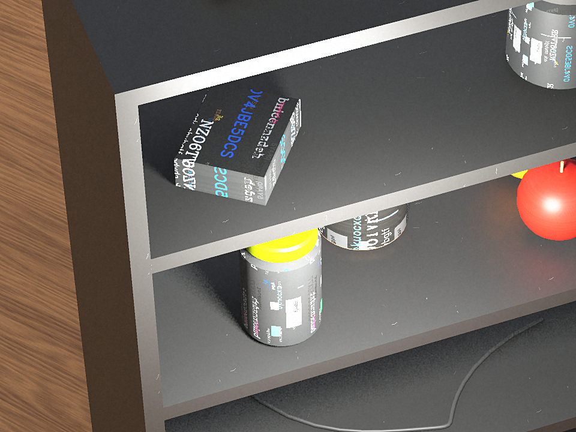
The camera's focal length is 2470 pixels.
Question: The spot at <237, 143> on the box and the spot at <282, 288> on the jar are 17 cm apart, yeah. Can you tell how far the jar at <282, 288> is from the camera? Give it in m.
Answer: 2.41

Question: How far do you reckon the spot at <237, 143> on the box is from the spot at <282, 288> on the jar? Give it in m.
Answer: 0.17

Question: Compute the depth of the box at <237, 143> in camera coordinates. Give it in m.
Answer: 2.32

